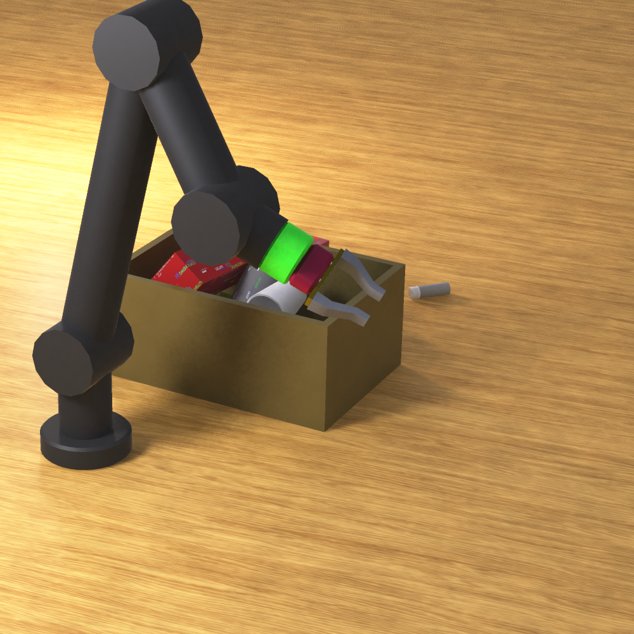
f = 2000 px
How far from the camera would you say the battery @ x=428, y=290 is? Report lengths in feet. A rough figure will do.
11 ft
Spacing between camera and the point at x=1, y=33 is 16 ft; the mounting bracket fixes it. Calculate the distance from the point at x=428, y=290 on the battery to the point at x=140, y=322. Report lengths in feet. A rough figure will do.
2 ft
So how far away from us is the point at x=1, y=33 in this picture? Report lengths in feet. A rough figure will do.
16 ft
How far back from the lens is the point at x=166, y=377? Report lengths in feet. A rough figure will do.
10 ft
